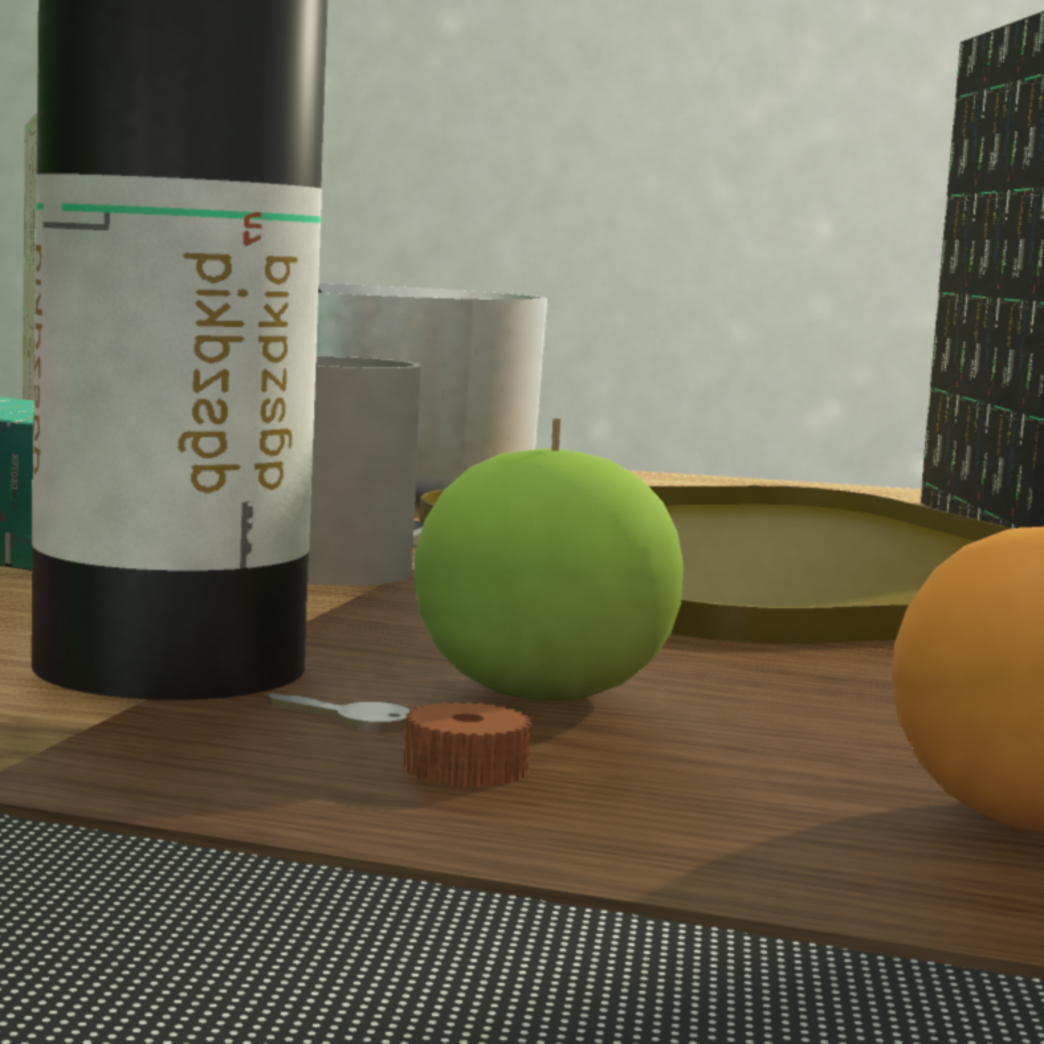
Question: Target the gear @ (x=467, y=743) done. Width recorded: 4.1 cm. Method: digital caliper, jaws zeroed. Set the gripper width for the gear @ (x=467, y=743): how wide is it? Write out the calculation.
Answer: True span ≈ 4.1 cm (as stated)
Answer: 4.1 cm
